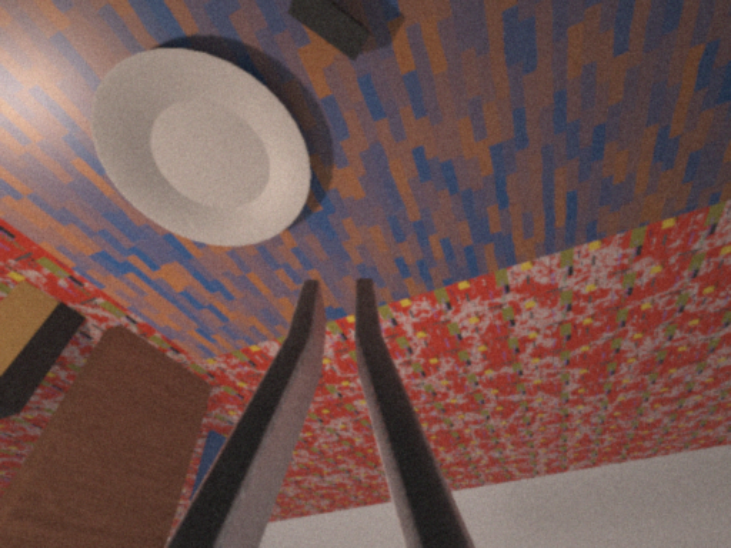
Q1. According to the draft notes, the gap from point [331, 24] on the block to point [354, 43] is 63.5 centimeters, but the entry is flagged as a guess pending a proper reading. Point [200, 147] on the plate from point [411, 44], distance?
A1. 24.1 centimeters

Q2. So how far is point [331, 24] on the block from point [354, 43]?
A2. 2.3 centimeters

